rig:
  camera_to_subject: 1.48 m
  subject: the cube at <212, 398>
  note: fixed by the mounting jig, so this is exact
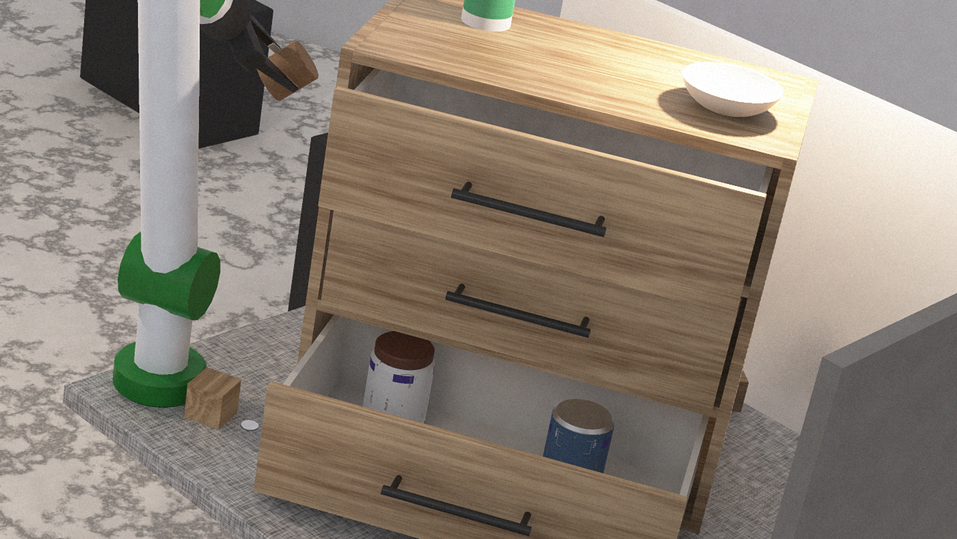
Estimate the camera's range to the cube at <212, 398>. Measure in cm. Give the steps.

Distance = 148.0 cm, as given
Answer: 148.0 cm
